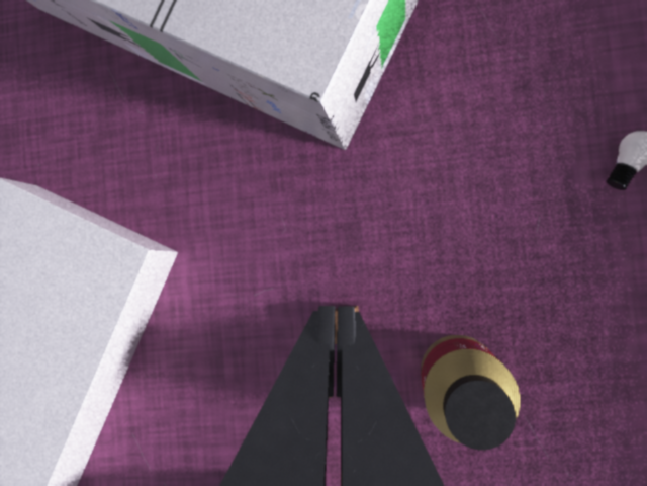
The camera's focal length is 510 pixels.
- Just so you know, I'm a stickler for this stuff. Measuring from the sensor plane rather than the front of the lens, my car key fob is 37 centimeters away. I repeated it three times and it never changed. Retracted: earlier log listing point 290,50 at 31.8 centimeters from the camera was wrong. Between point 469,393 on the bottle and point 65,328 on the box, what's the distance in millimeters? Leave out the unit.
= 241
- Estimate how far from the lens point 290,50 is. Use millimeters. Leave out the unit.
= 239
